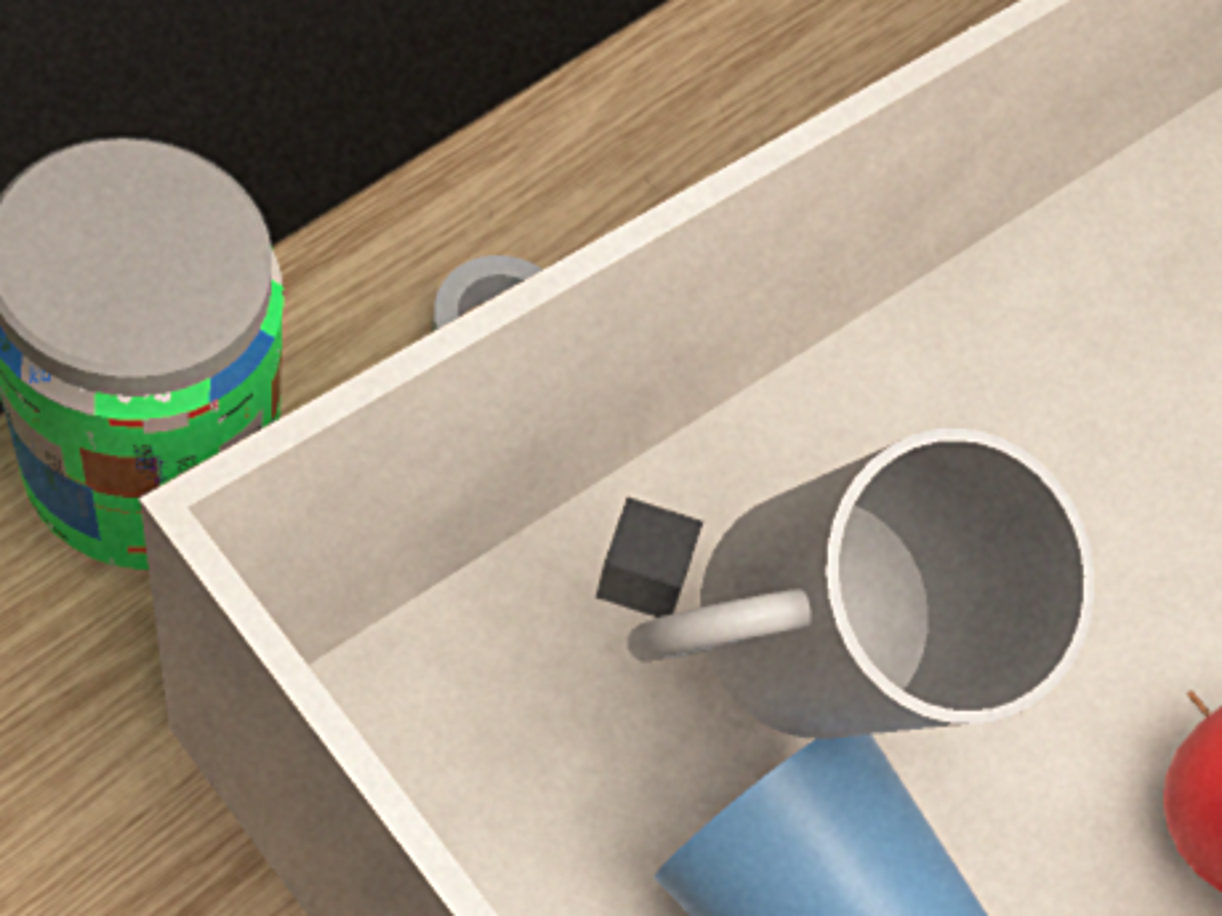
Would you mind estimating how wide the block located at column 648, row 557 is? approx. 2 centimetres
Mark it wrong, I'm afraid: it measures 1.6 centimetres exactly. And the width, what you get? 1.6 centimetres
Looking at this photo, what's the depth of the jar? approx. 40.1 centimetres
